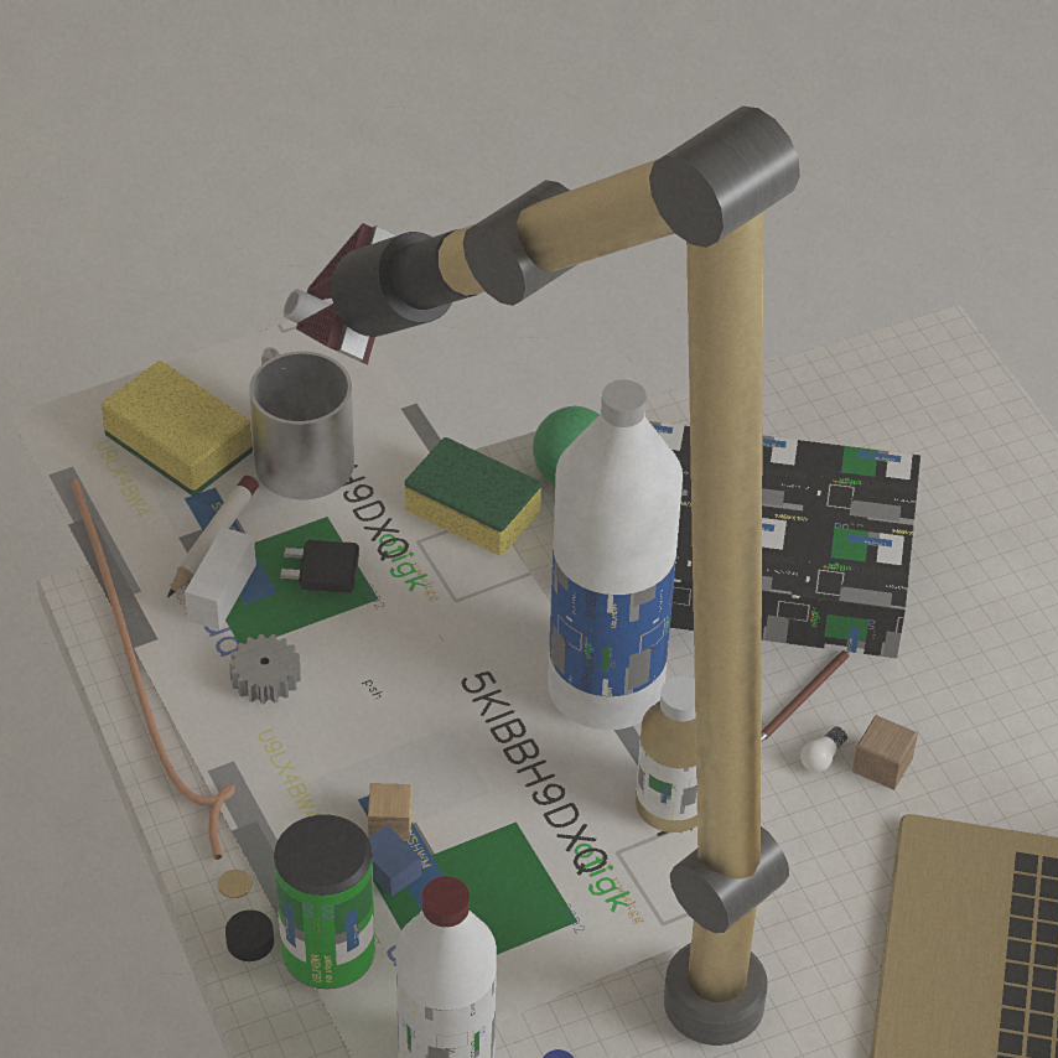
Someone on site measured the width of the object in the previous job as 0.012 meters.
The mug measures 0.08 meters across.
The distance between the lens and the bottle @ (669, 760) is 2.05 meters.
